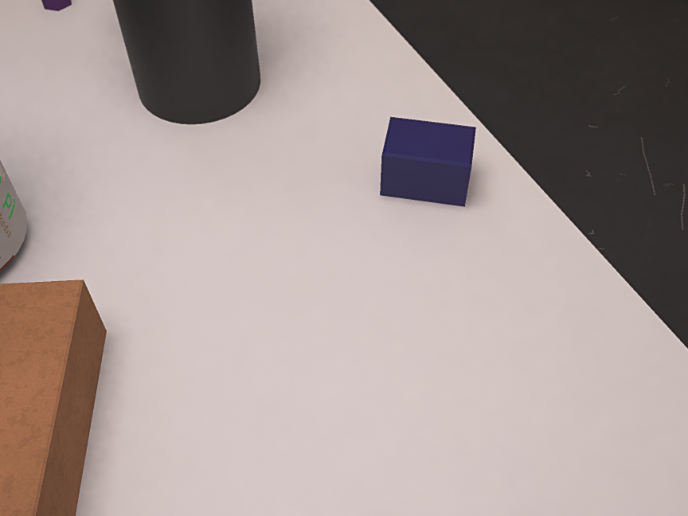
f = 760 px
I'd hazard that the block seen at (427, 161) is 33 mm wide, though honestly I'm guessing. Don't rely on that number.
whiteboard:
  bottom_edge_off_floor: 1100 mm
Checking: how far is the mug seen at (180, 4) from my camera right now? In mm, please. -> 335 mm.
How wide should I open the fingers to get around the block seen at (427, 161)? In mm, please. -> 39 mm.
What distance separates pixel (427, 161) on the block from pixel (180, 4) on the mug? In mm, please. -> 128 mm.
